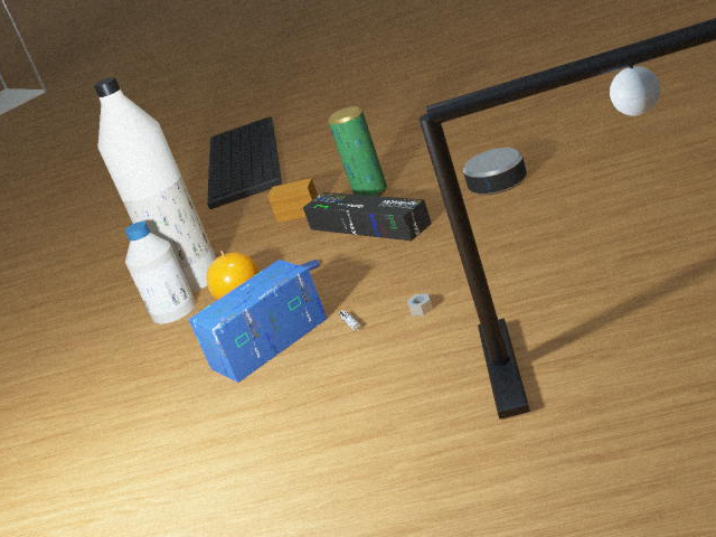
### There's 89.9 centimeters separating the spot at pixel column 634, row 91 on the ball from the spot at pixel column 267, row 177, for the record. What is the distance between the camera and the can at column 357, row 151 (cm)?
145.3 centimeters

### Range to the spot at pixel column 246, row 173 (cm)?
171.4 centimeters

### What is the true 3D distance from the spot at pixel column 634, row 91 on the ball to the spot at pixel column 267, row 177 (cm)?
89.9 centimeters

